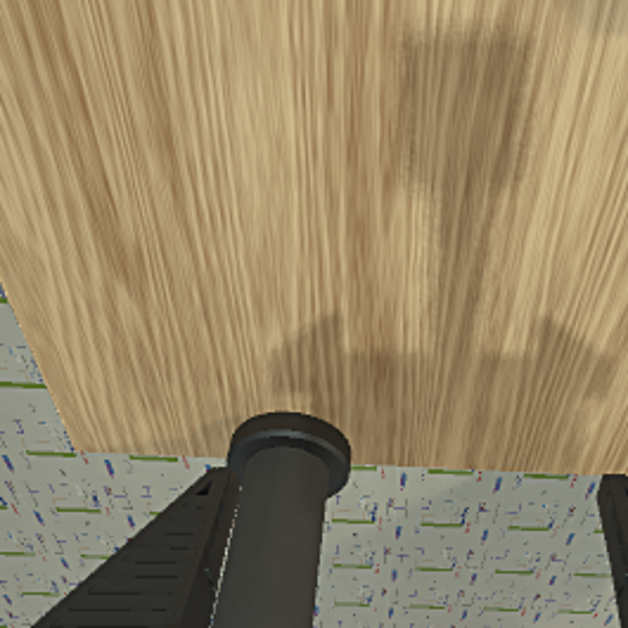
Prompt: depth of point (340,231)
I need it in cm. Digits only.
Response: 39.8

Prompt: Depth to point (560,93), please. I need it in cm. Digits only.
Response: 33.1

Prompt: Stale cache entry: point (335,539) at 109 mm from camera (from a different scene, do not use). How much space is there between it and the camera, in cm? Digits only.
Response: 185.4

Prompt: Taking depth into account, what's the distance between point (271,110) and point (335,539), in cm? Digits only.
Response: 165.4

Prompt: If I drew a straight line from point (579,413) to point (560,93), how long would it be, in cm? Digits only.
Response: 23.4

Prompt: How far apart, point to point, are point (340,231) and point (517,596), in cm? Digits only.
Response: 190.7

